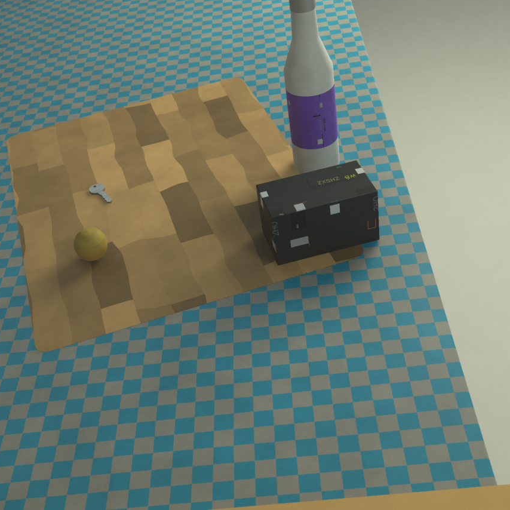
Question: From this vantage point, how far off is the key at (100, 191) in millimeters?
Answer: about 1088mm

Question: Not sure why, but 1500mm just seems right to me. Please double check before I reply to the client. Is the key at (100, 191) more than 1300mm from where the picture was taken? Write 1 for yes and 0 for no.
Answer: 0

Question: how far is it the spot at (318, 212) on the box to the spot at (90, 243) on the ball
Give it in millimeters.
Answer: about 268mm

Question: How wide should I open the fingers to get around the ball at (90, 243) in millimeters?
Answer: about 39mm

